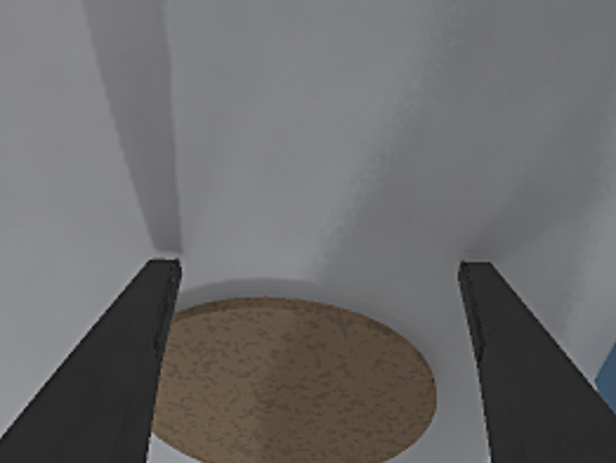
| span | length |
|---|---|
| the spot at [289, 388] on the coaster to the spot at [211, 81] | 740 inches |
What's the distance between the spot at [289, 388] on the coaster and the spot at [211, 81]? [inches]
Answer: I think there's been a mix-up: it looks like 4 inches, not 740 inches.
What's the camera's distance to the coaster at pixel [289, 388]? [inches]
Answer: ~7.3 inches
